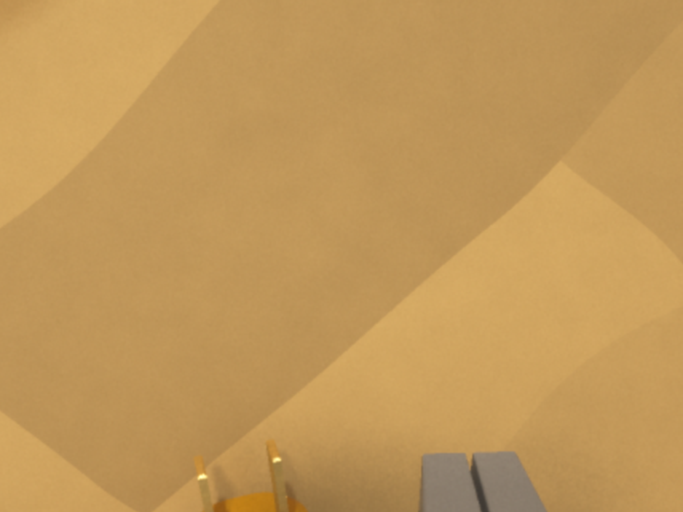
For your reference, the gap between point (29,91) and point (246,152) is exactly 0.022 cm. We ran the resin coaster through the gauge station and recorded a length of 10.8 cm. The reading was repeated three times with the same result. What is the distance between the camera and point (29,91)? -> 13 cm
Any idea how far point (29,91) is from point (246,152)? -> It looks closer to 3.4 cm, so I'd double-check that 0.022 cm.
